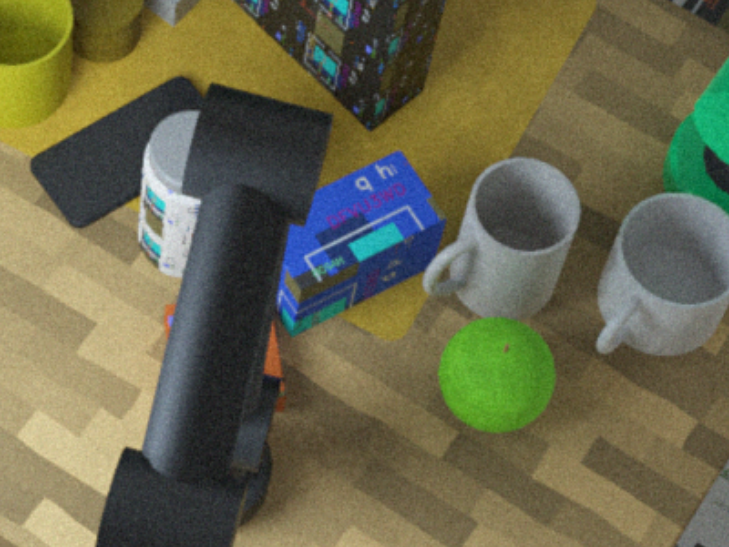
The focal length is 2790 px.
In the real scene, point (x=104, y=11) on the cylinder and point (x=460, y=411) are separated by 0.4 meters, point to point.
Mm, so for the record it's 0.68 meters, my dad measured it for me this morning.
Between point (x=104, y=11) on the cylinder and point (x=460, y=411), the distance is 0.68 meters.
